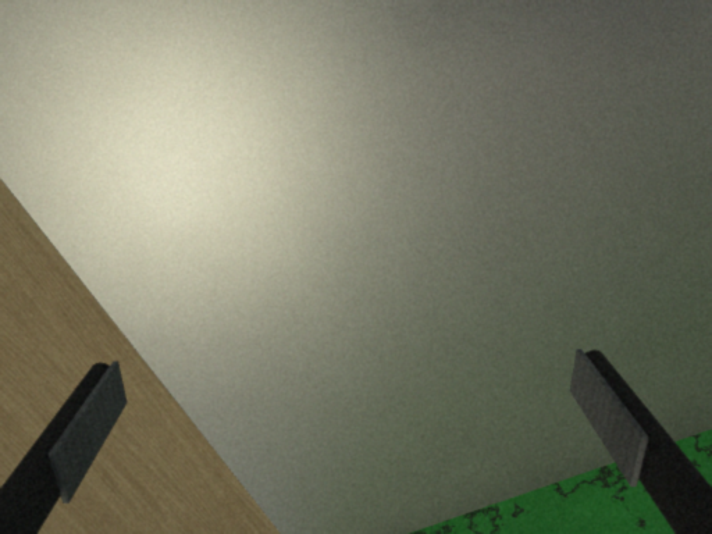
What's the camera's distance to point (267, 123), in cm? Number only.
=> 34.2
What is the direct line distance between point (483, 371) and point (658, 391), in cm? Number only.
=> 15.5
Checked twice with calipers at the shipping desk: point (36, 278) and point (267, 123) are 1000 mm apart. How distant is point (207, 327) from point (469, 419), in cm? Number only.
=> 21
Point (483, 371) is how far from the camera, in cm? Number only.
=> 40.4
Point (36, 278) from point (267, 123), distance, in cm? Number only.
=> 100
